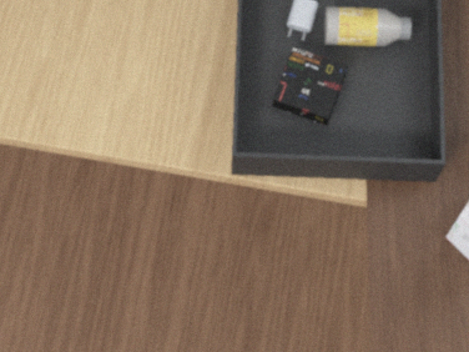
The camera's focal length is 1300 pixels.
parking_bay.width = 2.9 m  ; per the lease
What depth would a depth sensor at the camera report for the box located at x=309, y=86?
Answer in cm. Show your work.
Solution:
Physical span ≈ 7.3 cm
Edge pixels: (282, 76), (337, 95)
Span in the image = √((337 − 282)² + (95 − 76)²) = 58 px
Distance = focal length × physical span ÷ span in the image = 1300 × 7.3 ÷ 58 = 163.6 cm
